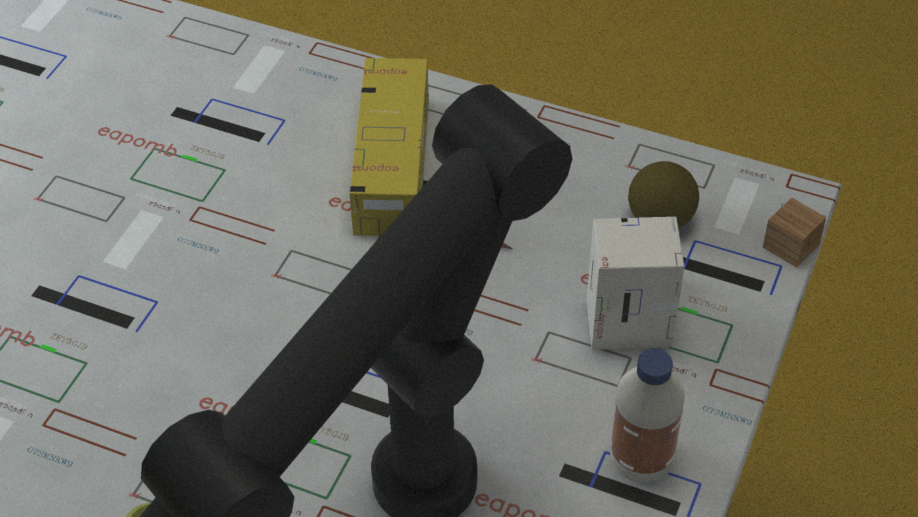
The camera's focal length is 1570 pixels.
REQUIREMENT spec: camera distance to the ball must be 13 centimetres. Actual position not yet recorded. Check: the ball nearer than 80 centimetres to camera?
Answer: No.
